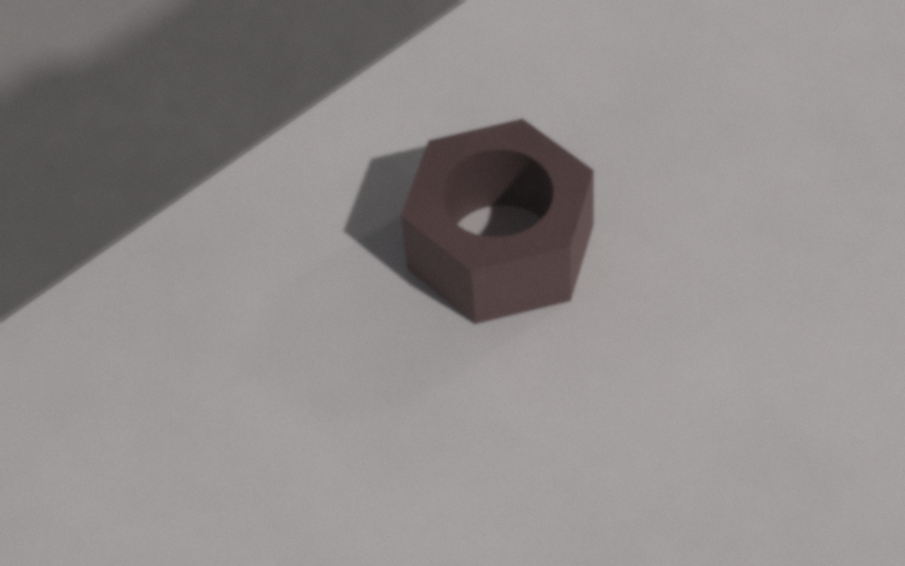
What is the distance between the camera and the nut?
Around 48 centimeters.
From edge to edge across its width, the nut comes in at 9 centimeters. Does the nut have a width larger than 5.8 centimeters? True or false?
true
